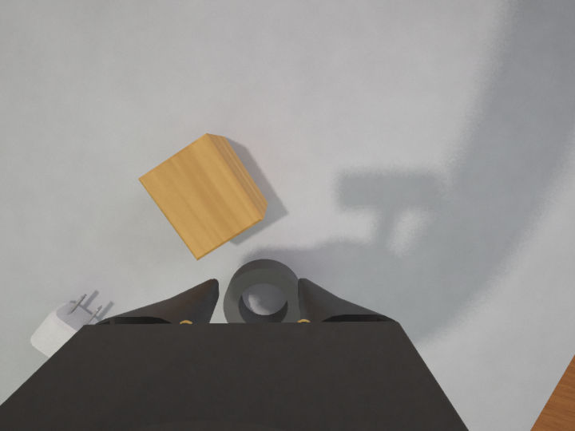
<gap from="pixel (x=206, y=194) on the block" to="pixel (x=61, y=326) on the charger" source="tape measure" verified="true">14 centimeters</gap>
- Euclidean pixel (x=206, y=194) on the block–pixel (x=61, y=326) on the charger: 14 centimeters
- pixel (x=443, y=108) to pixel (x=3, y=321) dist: 33 centimeters
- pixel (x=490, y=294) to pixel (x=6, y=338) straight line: 35 centimeters
